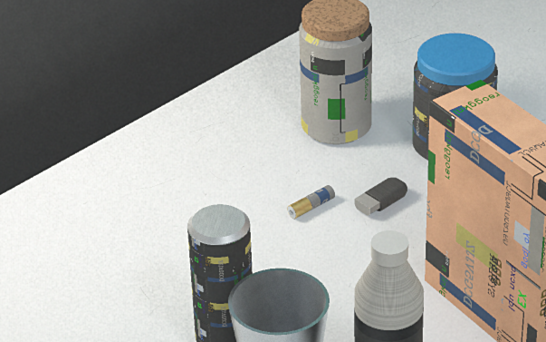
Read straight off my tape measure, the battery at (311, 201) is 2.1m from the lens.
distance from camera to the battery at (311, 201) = 2.1m.
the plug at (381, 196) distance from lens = 2.1m.
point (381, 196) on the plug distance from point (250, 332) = 0.4m.
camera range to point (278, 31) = 2.6m.
